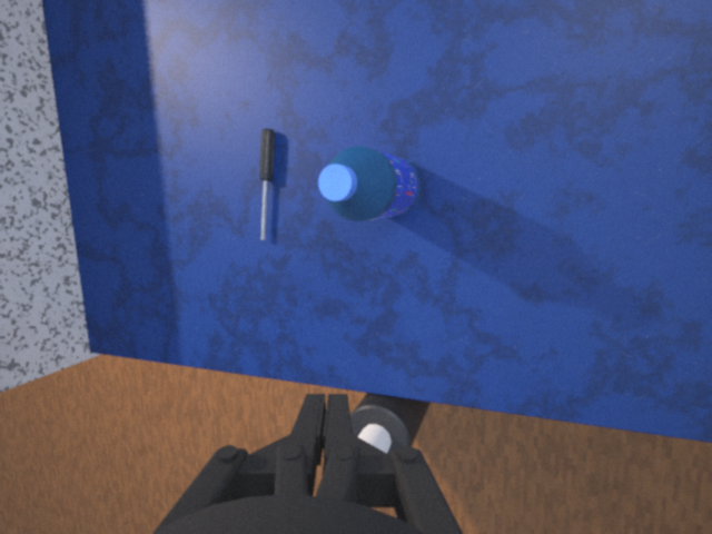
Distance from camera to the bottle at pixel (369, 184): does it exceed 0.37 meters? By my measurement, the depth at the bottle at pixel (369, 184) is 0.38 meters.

yes

